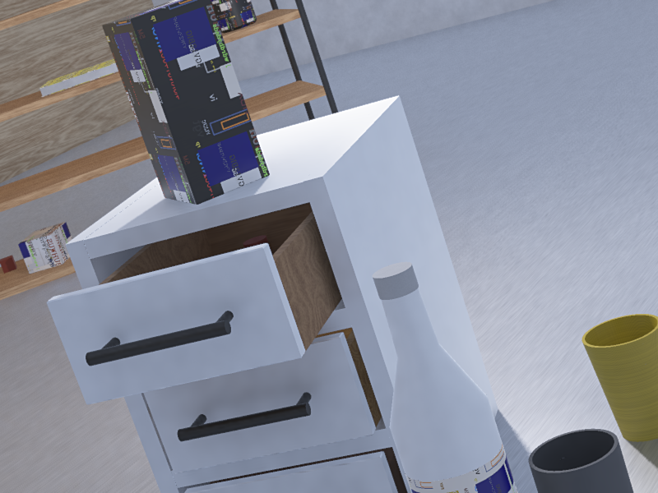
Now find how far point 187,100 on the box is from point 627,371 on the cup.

47.3 centimetres

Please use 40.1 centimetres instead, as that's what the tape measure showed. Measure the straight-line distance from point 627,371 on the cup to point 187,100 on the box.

40.1 centimetres

